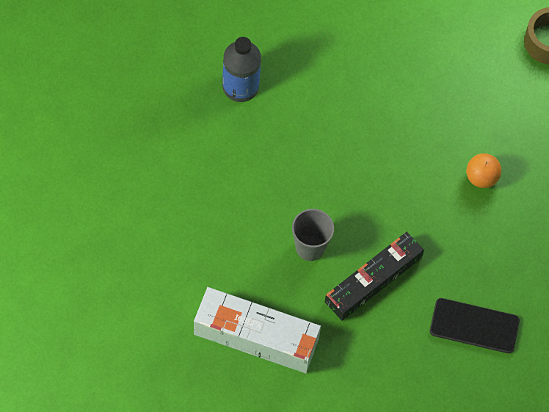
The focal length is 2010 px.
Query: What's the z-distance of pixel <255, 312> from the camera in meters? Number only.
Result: 3.5
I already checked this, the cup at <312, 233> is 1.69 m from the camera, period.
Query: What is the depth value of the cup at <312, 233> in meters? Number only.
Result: 1.69
